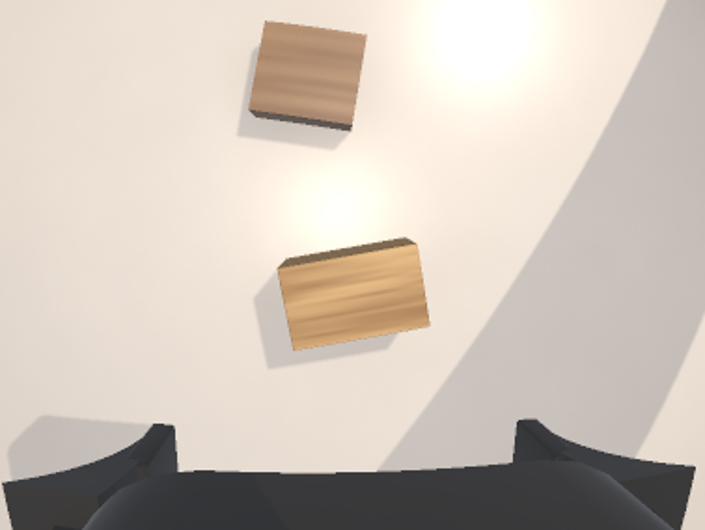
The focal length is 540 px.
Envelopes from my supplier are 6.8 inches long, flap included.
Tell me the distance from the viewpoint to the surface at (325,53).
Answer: roughly 6 inches
